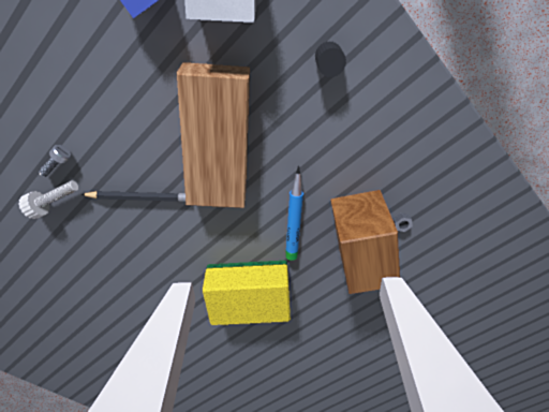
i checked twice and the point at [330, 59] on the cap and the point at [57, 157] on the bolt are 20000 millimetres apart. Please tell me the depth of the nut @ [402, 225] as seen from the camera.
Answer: 400 millimetres
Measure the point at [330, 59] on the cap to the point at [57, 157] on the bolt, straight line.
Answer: It looks closer to 239 millimetres, so I'd double-check that 20000 millimetres.
